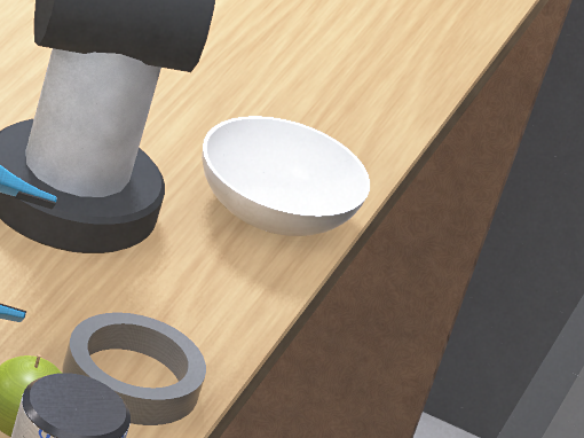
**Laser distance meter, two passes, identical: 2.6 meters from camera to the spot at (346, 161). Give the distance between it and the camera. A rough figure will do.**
2.6 meters.

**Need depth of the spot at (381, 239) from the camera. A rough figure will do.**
3.3 meters.

